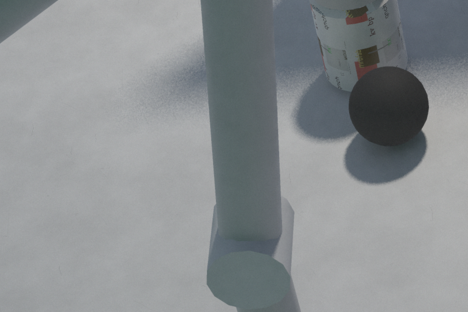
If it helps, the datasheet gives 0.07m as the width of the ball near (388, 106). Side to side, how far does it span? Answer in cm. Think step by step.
True size = 7.0 cm (from the question)
So the width is 7.0 cm.
